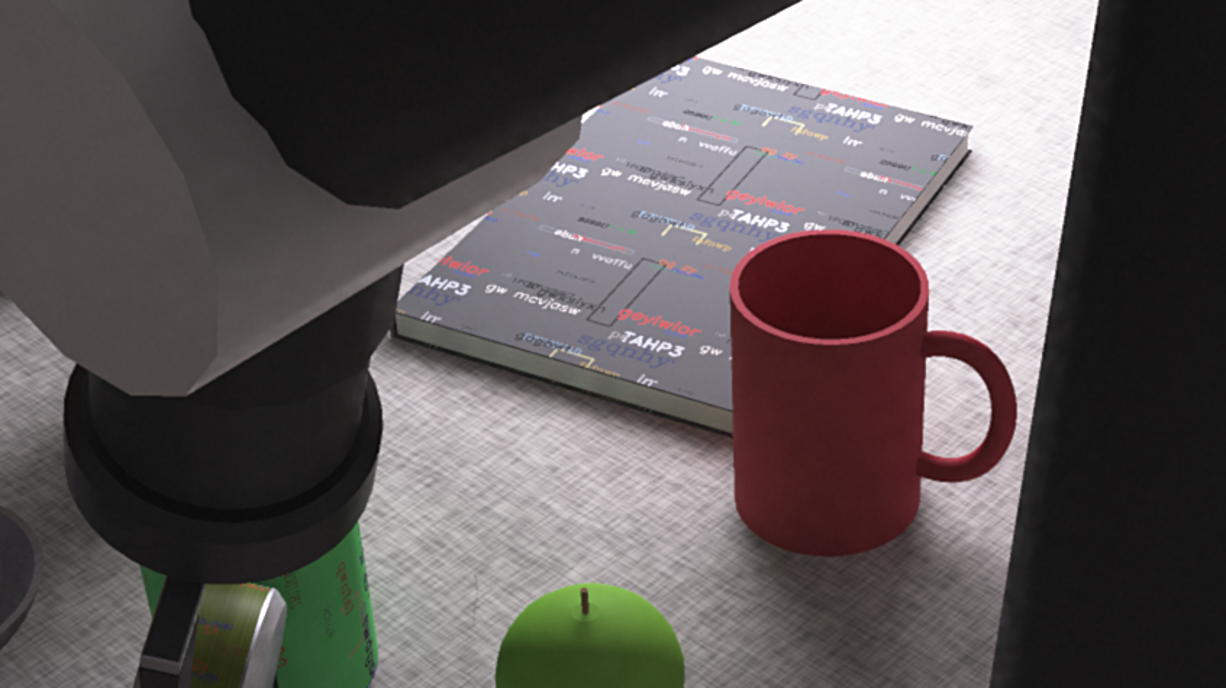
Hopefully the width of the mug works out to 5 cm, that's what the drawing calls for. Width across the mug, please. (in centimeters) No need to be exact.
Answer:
10 cm
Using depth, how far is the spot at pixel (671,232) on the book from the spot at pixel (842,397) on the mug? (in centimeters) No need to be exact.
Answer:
22 cm
